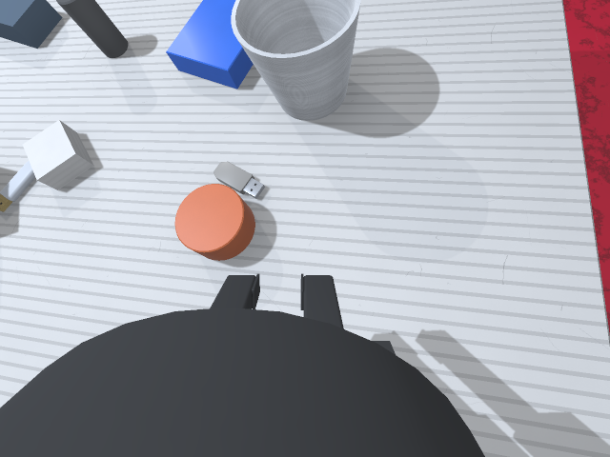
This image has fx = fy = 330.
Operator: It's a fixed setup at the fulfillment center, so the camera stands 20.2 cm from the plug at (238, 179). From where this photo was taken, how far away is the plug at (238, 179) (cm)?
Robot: 20.2
